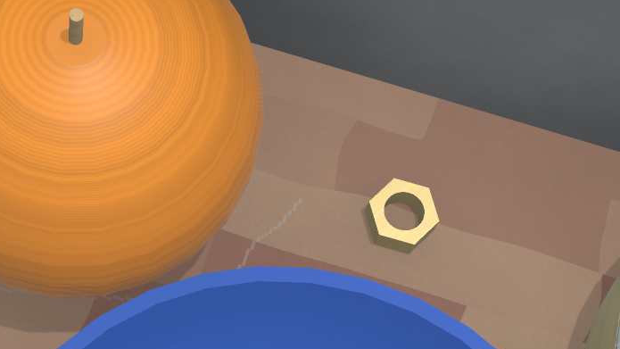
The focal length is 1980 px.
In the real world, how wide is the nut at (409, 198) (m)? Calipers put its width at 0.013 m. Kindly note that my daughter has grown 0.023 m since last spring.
0.013 m
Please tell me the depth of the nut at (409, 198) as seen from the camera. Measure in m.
approximately 0.368 m
